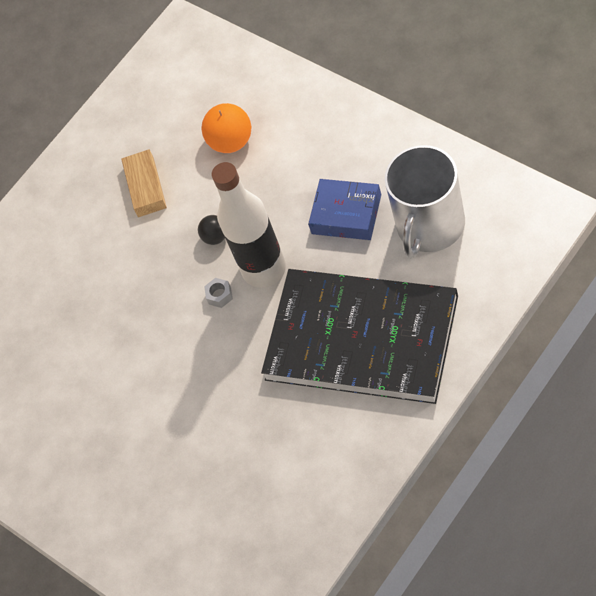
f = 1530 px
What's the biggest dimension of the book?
0.22 m or so.
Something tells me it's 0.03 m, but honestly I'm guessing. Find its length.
About 0.22 m.
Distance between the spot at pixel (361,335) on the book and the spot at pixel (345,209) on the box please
Roughly 0.18 m in a straight line.
